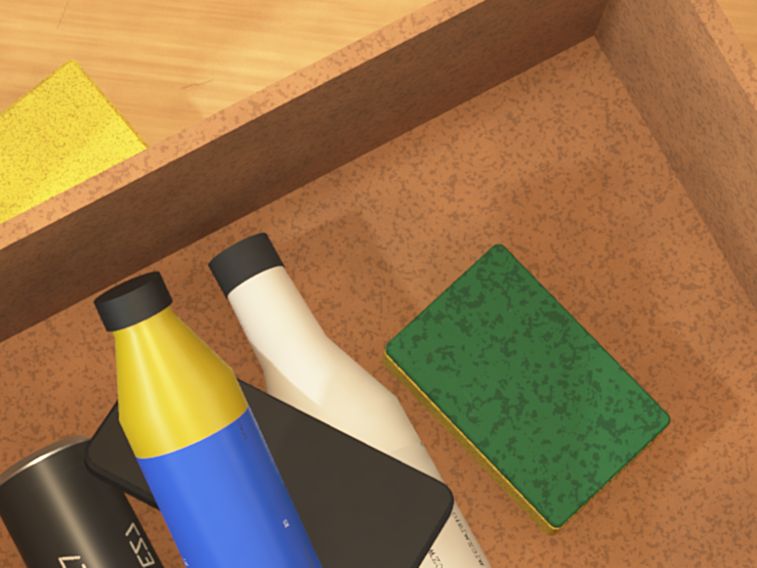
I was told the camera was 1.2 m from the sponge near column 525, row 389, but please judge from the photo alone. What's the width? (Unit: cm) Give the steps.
Distance ≈ 159.9 cm
Opposite edges: (464, 447), (585, 330)
Size in pixels = sqrt((585 - 464)^2 + (447 - 330)^2) = 168 px
Focal length ≈ 3600 px
Physical size = distance * size in pixels / focal length = 159.9 * 168 / 3600 = 7.5 cm
